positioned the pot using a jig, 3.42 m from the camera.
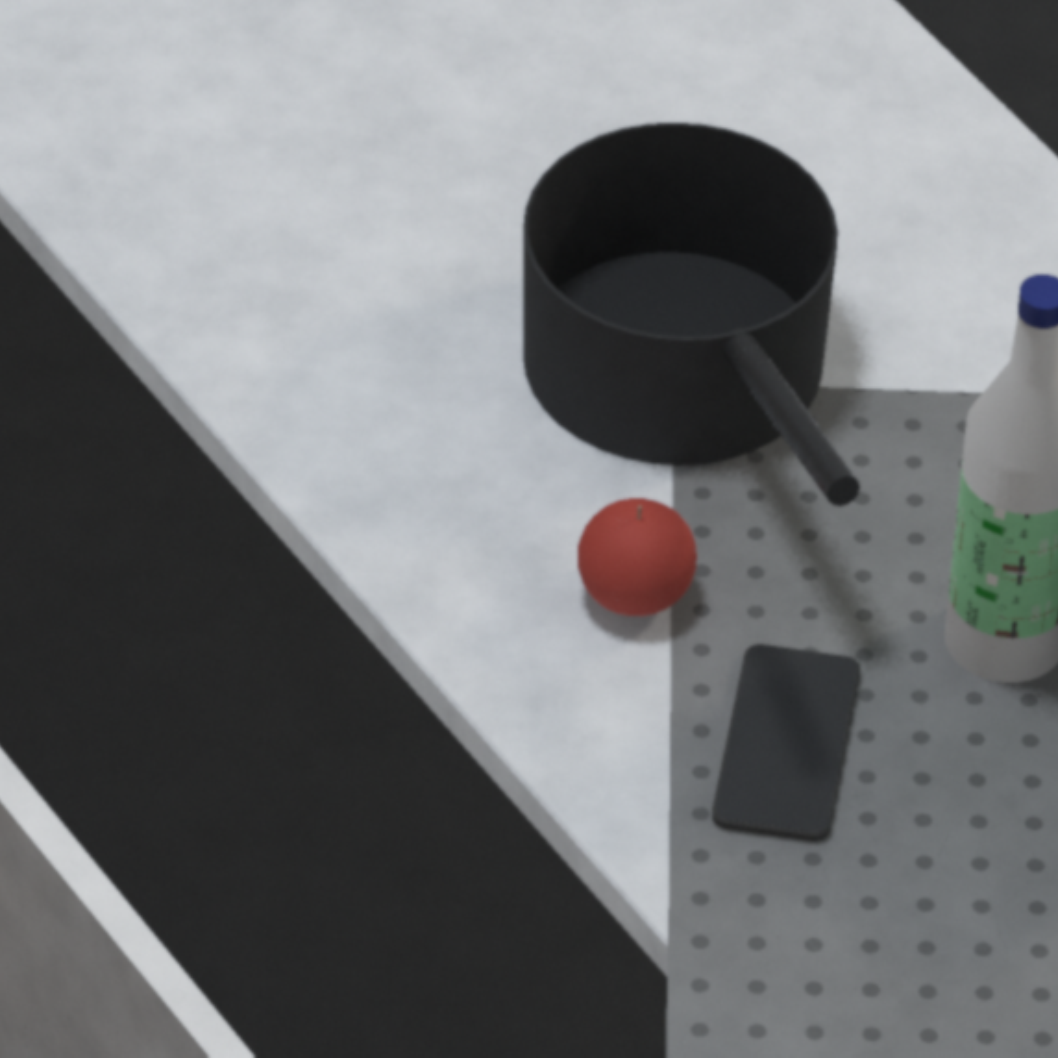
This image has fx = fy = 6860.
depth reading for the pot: 3.42 m.
